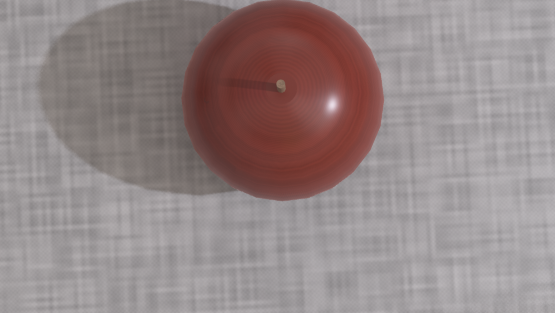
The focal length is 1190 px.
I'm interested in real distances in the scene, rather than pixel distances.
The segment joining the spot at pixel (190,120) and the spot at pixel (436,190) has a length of 9.3 centimeters.
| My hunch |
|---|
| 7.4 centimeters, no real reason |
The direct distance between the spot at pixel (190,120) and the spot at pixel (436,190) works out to 9.3 centimeters.
